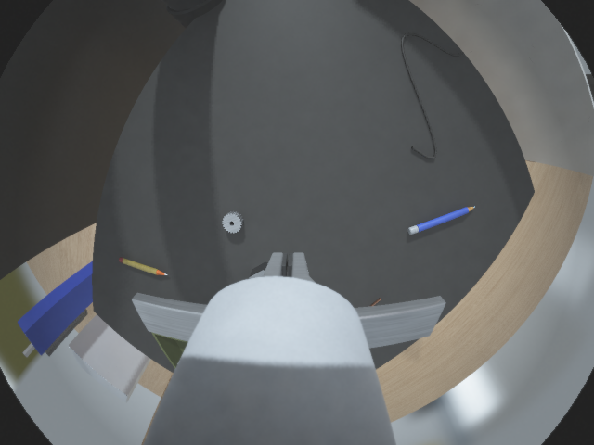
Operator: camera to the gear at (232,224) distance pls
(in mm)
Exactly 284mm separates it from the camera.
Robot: 284 mm, as you mentioned.
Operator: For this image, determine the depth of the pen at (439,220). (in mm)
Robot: That's 276 mm.
